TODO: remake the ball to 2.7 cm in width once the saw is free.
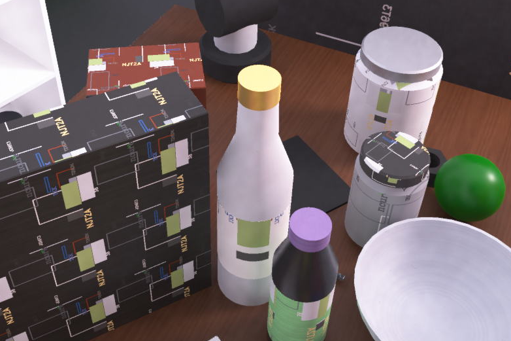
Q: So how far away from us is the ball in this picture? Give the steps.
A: True size ≈ 6.4 cm
Edges: (445, 162), (494, 212)
Size in the image = √((494 - 445)² + (212 - 162)²) = 70 px
Focal length ≈ 650 px
Depth = focal length × true size / size in the image = 650 × 6.4 / 70 = 59.4 cm
